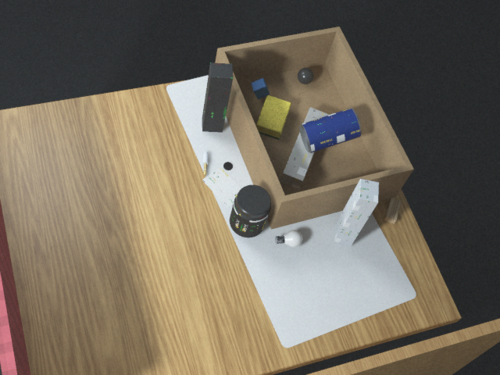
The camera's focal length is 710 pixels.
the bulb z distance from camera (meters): 1.46
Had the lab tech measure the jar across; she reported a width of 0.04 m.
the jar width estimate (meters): 0.04
